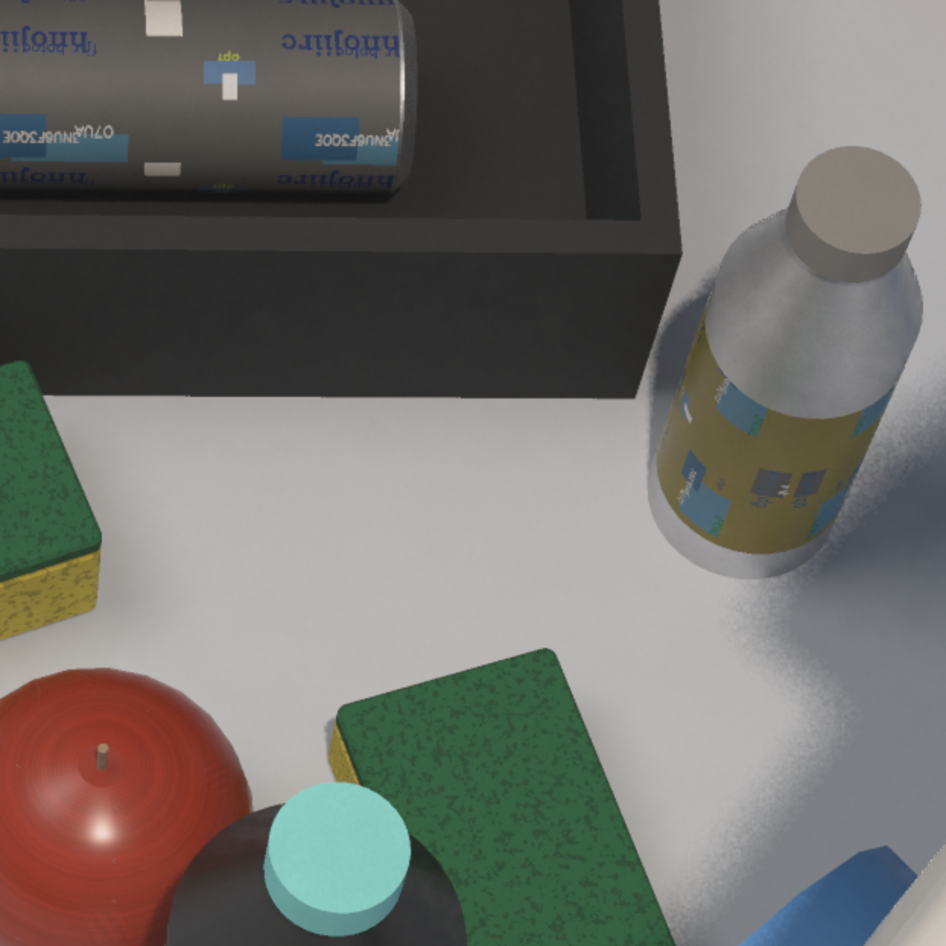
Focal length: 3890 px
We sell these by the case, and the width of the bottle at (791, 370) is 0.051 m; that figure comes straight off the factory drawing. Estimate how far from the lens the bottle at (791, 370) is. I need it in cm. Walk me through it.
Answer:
Real span = 5.1 cm (your figure)
Edges: (698, 327), (890, 395)
Span in the image = √((890 - 698)² + (395 - 327)²) = 204 px
Depth = focal length · real span / span in the image = 3890 · 5.1 / 204 = 97.2 cm
